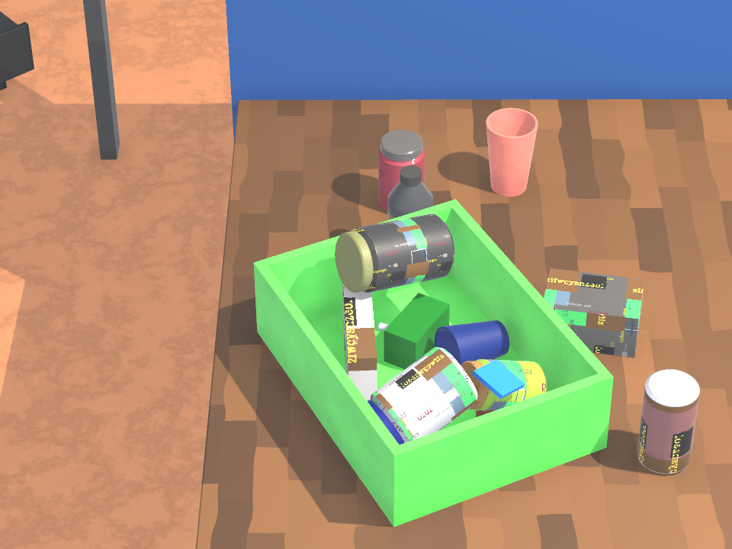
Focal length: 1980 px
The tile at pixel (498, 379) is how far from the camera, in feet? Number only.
8
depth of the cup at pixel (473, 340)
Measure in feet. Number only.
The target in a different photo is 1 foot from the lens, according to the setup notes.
8
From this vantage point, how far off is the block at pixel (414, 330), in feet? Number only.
8
